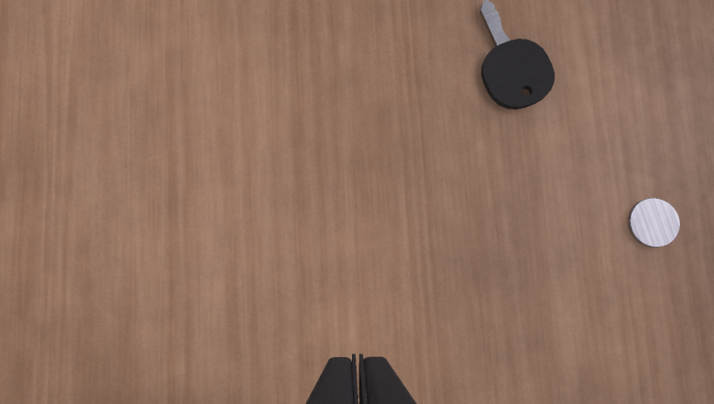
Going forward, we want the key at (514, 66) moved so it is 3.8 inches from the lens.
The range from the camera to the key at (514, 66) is 7.9 inches.
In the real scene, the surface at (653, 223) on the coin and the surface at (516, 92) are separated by 2.7 inches, point to point.
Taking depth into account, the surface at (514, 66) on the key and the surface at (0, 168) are 7.8 inches apart.
